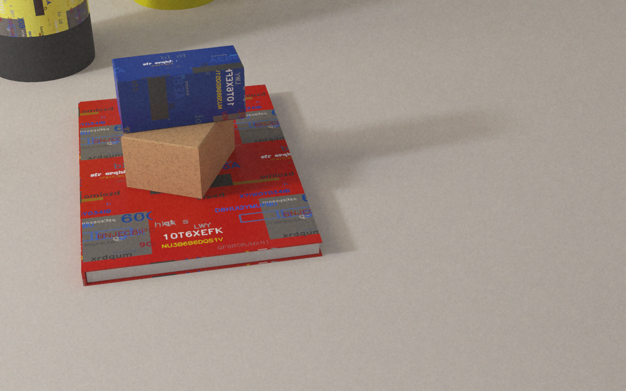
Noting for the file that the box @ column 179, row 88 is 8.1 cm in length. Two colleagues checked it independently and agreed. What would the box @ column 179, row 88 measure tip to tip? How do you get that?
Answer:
Real size = 8.1 cm (given)
So the length is 8.1 cm.
